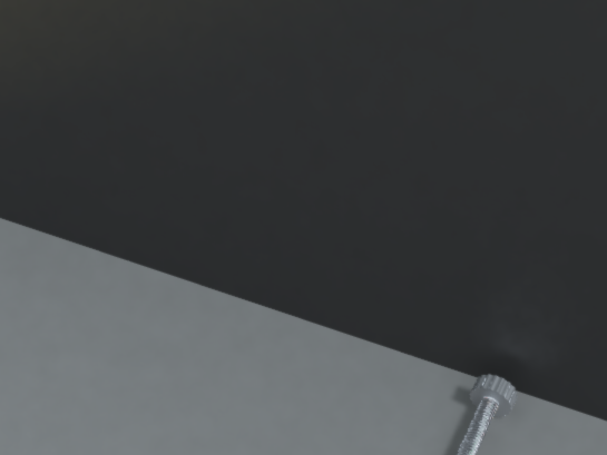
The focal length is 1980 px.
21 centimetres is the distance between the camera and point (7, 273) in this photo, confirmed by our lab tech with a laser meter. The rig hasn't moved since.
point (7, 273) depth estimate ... 21 centimetres.
